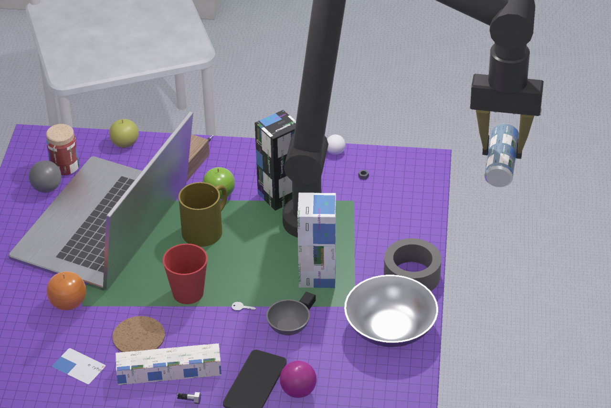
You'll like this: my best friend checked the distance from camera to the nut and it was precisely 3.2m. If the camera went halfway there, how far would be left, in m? 1.6m
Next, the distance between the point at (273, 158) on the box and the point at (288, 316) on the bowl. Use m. 0.32m
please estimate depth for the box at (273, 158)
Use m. 3.03m
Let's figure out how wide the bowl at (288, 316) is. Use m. 0.08m
